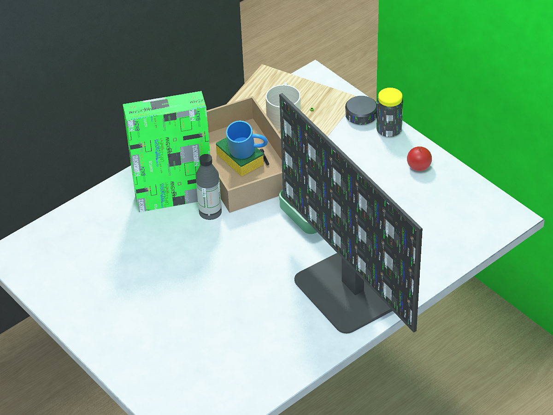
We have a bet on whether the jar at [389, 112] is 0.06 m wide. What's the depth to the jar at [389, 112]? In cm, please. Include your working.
Actual size ≈ 6.5 cm
Endpoints: (377, 111), (402, 112)
Size in pixels = √((402 − 377)² + (112 − 111)²) = 25 px
Focal length ≈ 1450 px
Depth = focal length × actual size / size in pixels = 1450 × 6.5 / 25 = 377.0 cm
